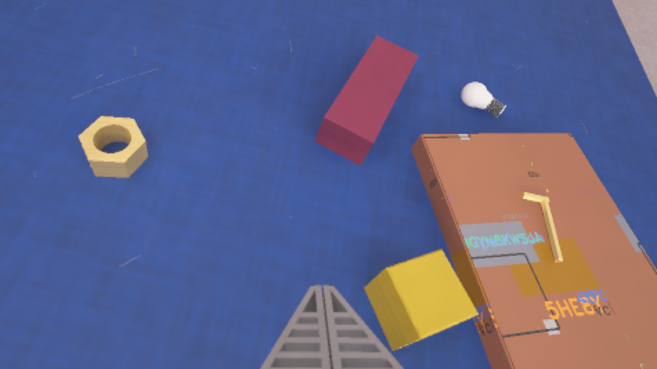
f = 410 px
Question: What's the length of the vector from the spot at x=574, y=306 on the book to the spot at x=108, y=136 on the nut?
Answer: 29.1 cm

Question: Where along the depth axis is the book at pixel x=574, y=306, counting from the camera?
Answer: 25.4 cm

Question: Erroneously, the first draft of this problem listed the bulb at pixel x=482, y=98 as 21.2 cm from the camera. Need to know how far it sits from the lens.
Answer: 33.5 cm

